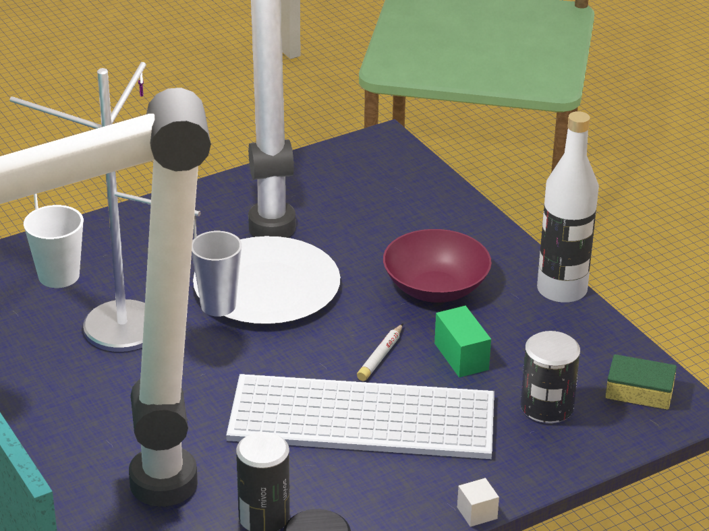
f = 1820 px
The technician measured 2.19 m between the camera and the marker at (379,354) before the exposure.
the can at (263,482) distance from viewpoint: 1.91 m
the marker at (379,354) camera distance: 2.19 m
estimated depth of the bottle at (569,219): 2.23 m
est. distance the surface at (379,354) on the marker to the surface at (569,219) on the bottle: 0.29 m
